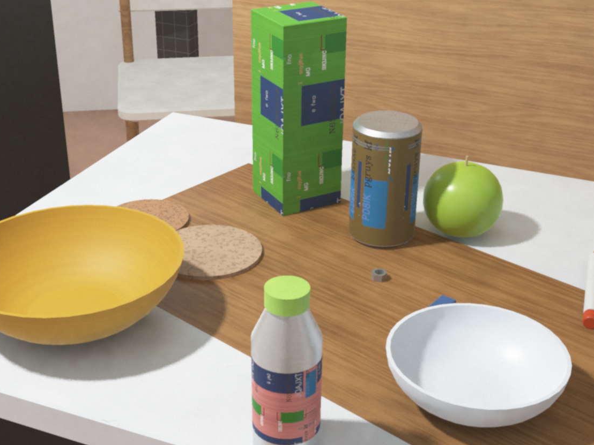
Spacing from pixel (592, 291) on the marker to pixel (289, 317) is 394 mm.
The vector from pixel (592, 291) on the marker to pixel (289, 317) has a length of 394 mm.
